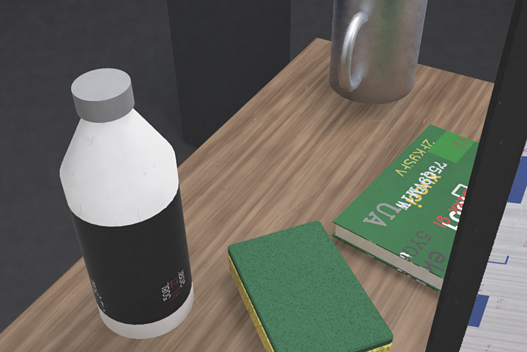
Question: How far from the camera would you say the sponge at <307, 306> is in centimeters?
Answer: 39.3

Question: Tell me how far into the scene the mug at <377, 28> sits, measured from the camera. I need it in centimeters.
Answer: 54

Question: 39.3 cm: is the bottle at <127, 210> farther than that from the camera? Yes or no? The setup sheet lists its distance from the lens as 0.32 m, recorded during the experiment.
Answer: No

